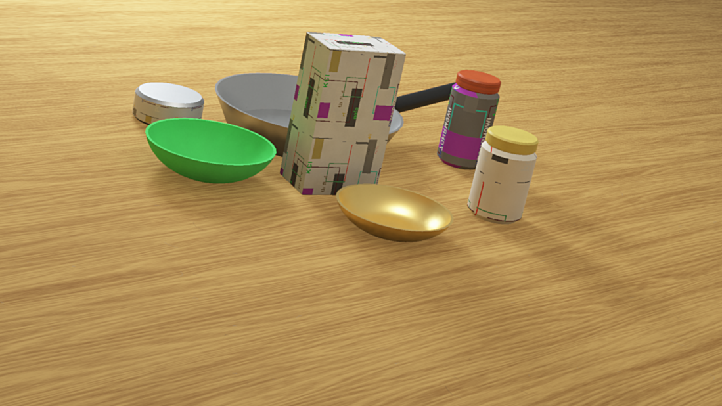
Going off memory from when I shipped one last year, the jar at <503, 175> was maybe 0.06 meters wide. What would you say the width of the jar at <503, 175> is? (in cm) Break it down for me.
Distance ≈ 148.2 cm
Edge pixels: (475, 168), (530, 182)
Size in the image = √((530 − 475)² + (182 − 168)²) = 57 px
Focal length ≈ 1320 px
Actual size = distance × size in the image / focal length = 148.2 × 57 / 1320 = 6.4 cm
